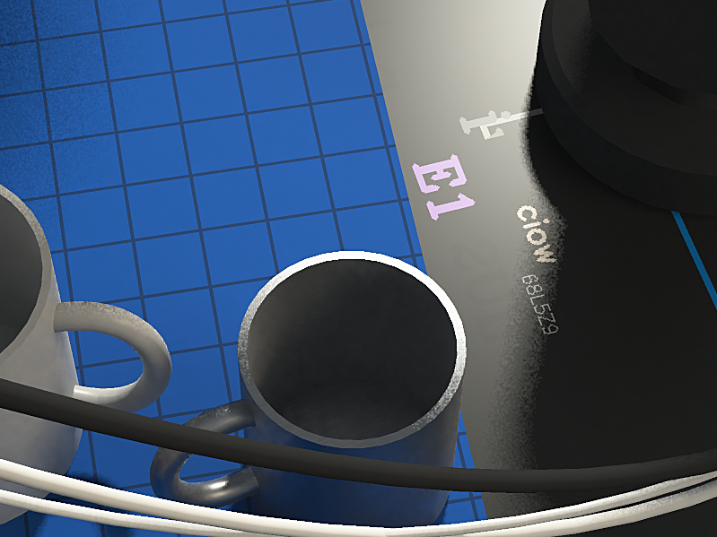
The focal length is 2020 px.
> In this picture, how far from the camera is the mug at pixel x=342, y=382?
753 millimetres
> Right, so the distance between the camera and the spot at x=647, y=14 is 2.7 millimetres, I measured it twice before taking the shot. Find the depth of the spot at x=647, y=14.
I think there's been a mix-up: it looks like 721 millimetres, not 2.7 millimetres.
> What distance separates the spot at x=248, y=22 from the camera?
850 millimetres
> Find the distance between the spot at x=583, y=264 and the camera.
788 millimetres
